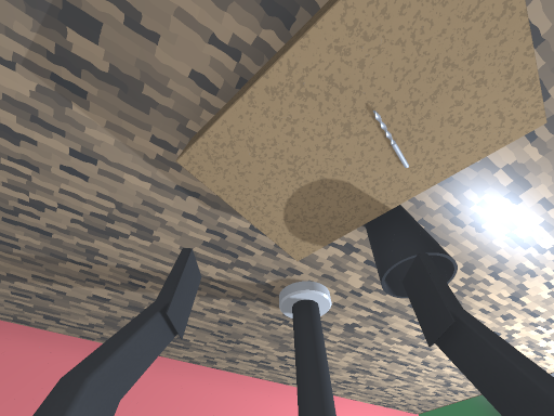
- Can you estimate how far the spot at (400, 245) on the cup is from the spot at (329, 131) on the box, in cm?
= 13.5
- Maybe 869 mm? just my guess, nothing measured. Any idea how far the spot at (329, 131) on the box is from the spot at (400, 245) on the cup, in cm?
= 13.5
